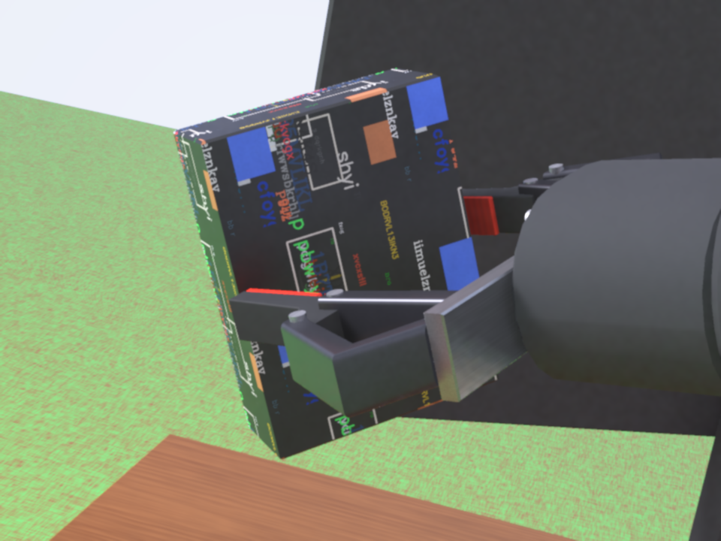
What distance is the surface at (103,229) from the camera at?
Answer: Maybe 383.5 cm.
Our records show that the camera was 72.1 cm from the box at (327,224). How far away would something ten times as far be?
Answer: That would be 721 cm.
